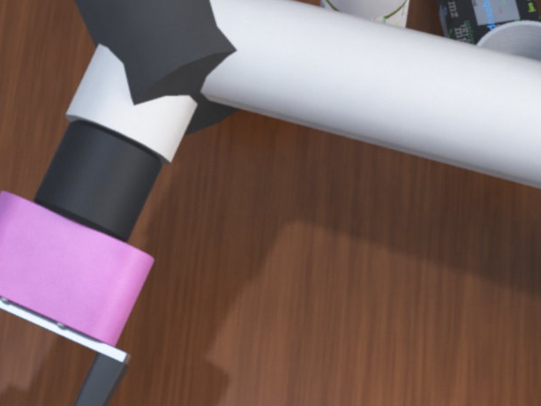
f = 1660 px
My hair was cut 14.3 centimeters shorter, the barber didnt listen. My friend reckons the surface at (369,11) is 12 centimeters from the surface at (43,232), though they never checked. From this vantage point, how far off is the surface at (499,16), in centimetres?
119.8 cm
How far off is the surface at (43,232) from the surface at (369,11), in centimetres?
29.5 cm
